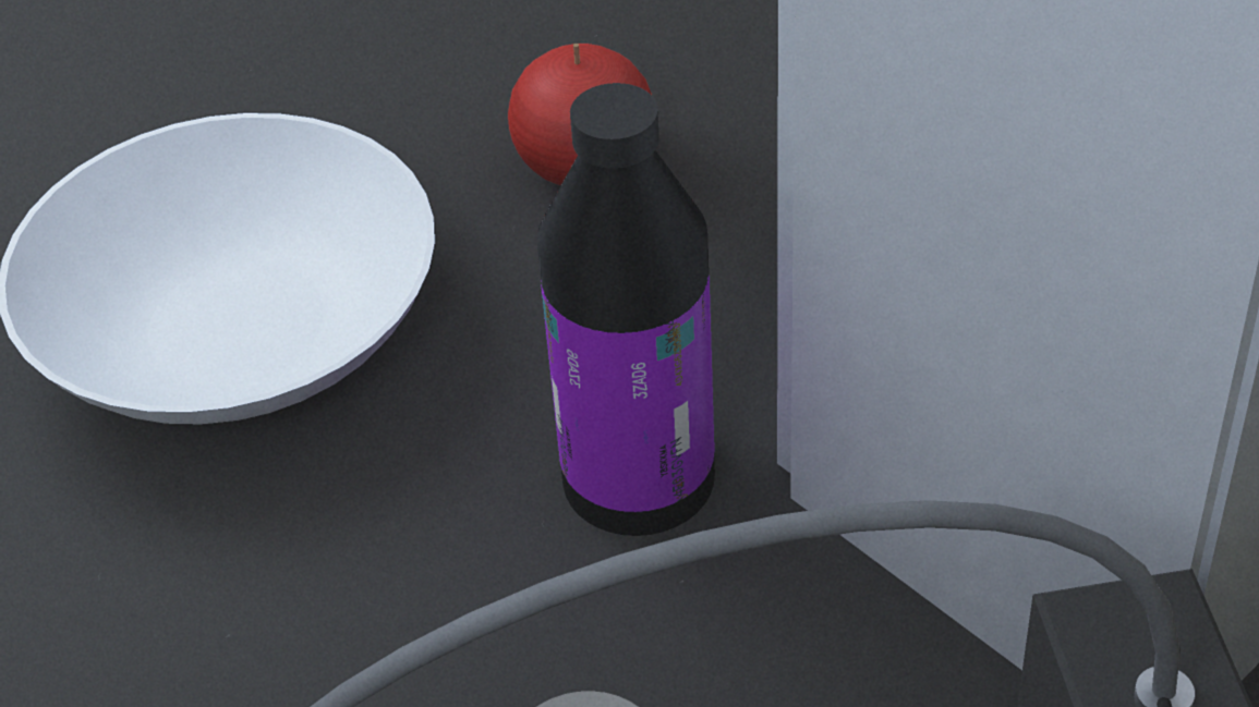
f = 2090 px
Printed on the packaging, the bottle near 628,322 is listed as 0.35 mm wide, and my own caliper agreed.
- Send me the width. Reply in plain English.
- It looks closer to 60 mm, so I'd double-check that 0.35 mm.
